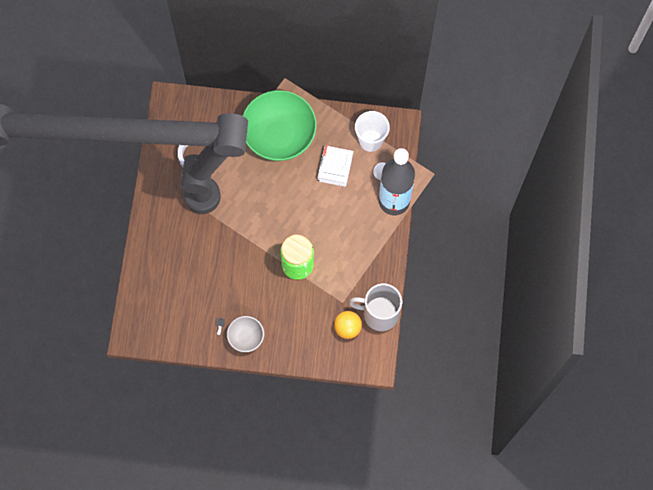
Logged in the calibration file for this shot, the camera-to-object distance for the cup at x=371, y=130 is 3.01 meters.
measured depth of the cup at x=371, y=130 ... 3.01 meters
